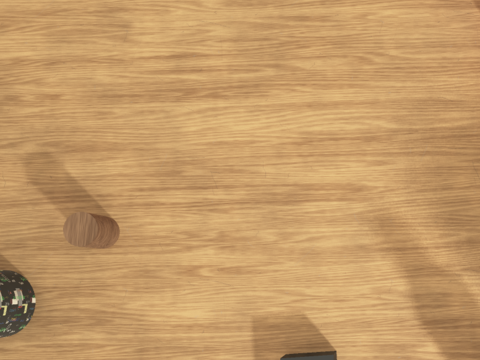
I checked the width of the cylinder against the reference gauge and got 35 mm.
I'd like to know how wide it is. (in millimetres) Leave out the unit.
35
